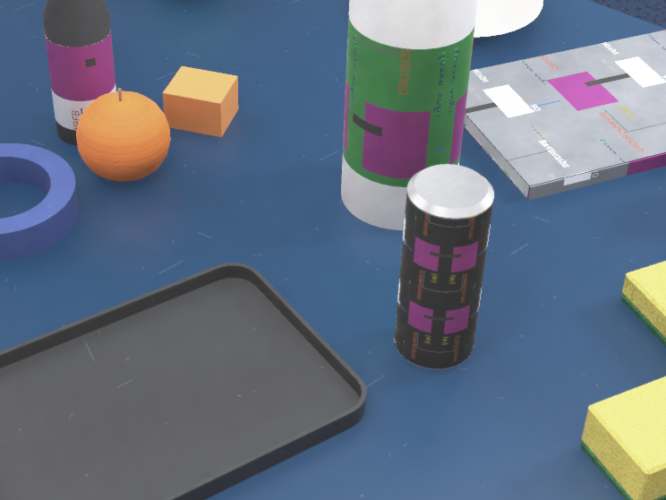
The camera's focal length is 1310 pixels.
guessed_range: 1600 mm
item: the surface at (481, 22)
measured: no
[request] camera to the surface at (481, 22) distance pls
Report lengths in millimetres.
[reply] 1204
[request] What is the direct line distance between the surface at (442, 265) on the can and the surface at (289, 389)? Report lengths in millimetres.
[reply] 130
